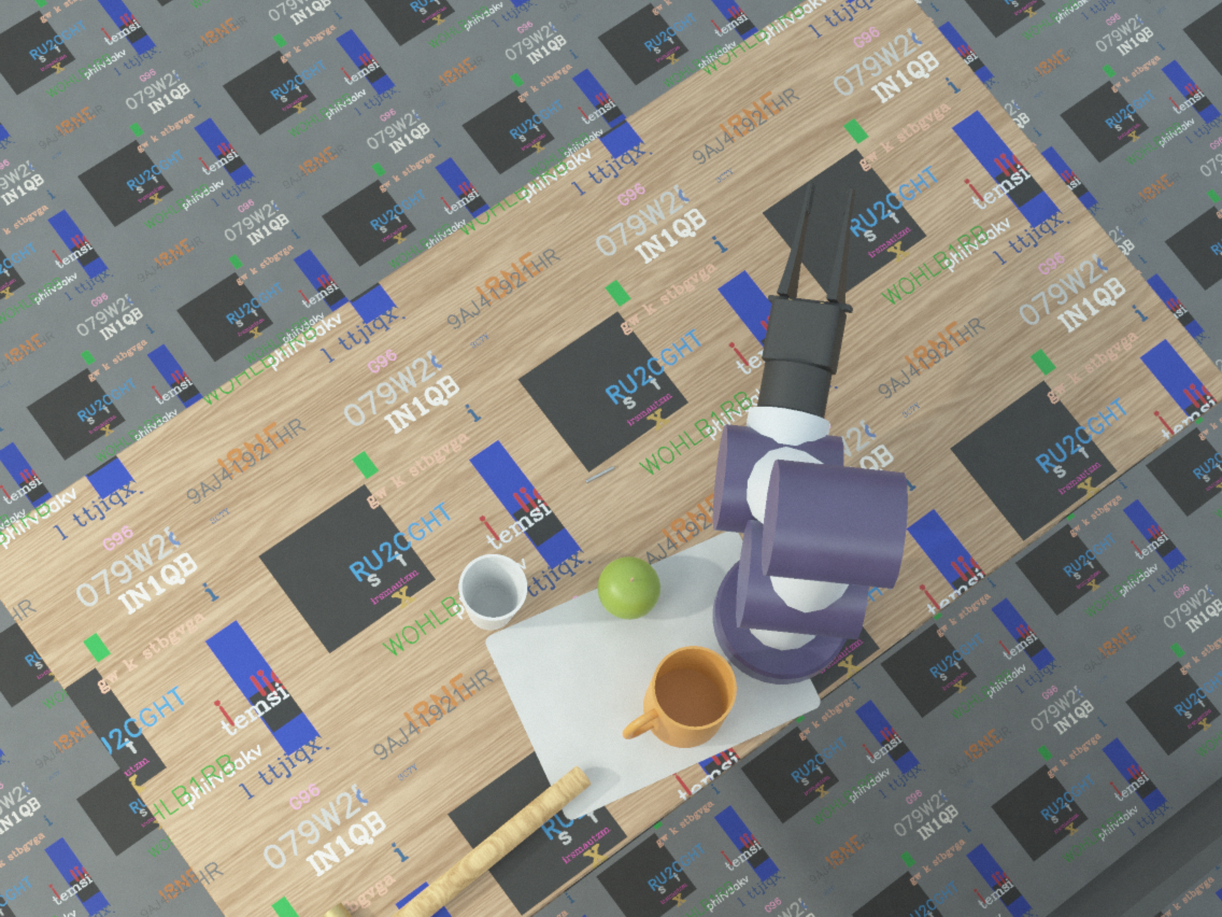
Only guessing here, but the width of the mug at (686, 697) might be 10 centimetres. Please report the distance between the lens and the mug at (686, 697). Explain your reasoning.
Physical span: about 8.5 cm
Opposite edges: (650, 684), (722, 723)
Span in the image = sqrt((722 - 650)^2 + (723 - 684)^2) = 82 px
Focal length: about 2630 px
Depth = focal length * physical span / span in the image = 2630 * 8.5 / 82 = 272.6 cm
